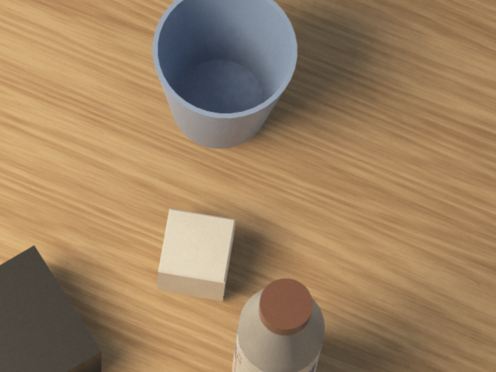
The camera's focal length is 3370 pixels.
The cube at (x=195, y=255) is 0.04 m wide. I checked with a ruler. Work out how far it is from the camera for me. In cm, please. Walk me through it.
Real size ≈ 4.0 cm (your figure)
Endpoints: (162, 249), (229, 260)
Size in pixels = sqrt((229 - 162)^2 + (260 - 249)^2) = 68 px
Distance = focal length * real size / size in pixels = 3370 * 4.0 / 68 = 198.2 cm
